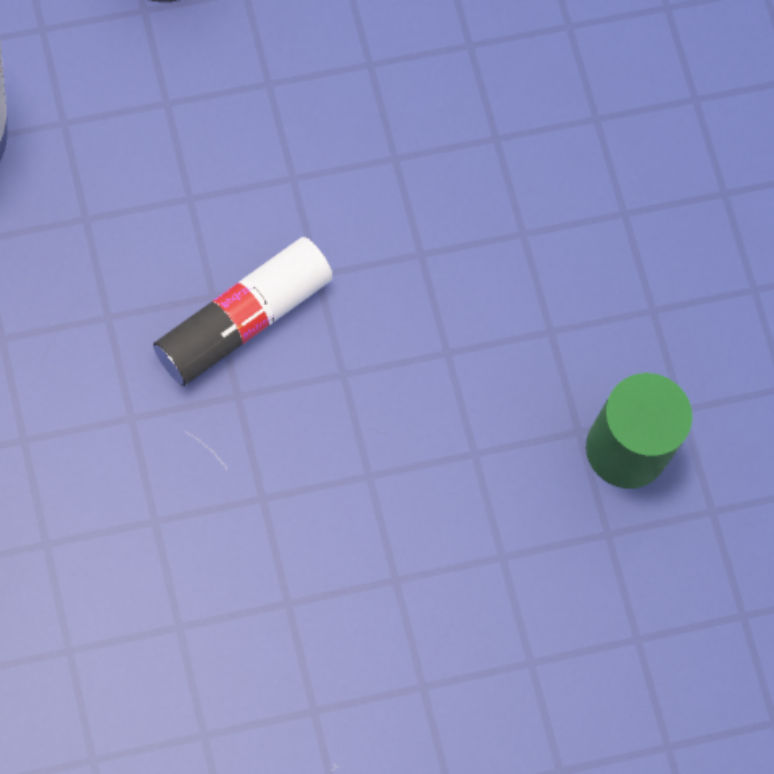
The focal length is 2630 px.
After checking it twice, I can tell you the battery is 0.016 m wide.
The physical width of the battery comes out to 0.016 m.
